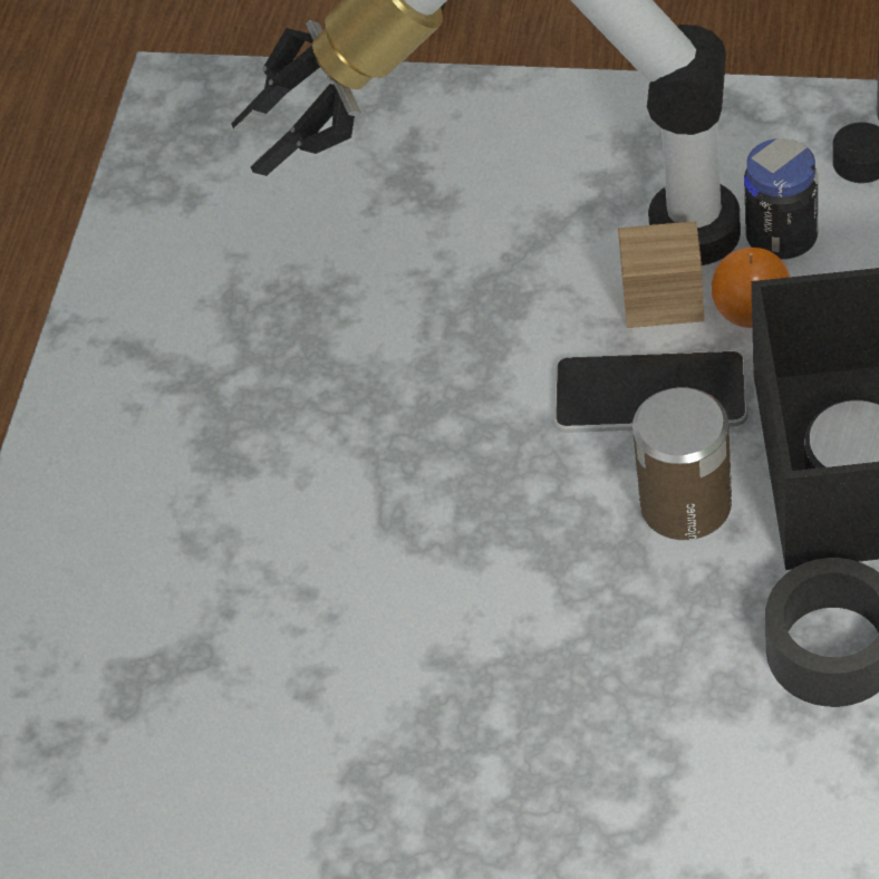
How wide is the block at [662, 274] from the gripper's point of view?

0.2 feet.

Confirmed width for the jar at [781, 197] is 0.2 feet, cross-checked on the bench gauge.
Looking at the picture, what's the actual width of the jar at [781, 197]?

0.2 feet.

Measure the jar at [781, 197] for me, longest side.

0.3 feet.

